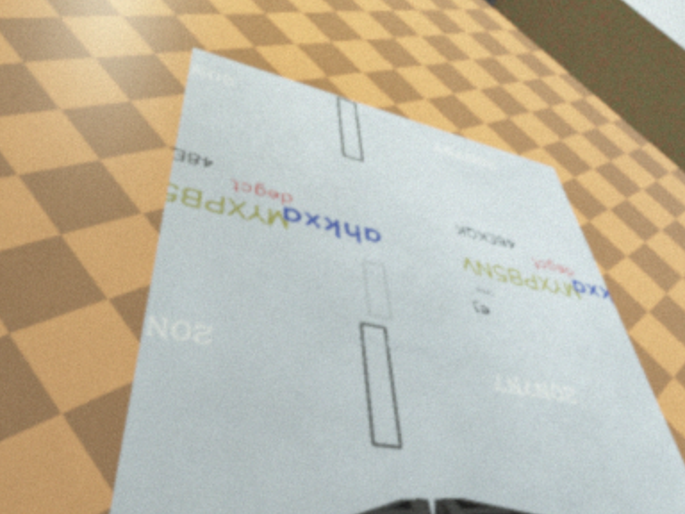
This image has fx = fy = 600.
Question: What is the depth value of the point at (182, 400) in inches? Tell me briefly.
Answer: Seen from the camera, the point at (182, 400) lies at a depth of 6.7 inches.

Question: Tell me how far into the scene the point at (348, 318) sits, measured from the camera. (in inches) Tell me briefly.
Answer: Measured from the camera, the point at (348, 318) is 8.4 inches away.

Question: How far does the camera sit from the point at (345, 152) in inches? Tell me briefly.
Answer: The camera is separated from the point at (345, 152) by 11.1 inches.

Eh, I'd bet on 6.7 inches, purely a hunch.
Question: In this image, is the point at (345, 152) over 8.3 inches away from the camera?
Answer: Yes

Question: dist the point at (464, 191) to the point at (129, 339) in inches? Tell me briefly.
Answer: Straight-line distance, the point at (464, 191) to the point at (129, 339): 7.2 inches.

